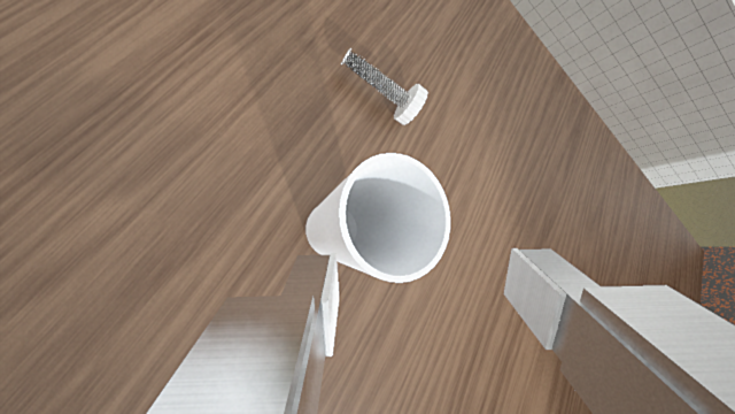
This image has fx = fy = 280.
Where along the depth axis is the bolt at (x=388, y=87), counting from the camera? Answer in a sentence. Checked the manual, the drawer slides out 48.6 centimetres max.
The range from the camera to the bolt at (x=388, y=87) is 26.3 centimetres.
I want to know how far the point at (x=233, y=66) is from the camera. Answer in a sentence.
The point at (x=233, y=66) has a depth from the camera of 22.8 centimetres.
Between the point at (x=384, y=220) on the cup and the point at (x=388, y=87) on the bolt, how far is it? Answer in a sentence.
Going straight from the point at (x=388, y=87) on the bolt to the point at (x=384, y=220) on the cup covers 13.1 centimetres.
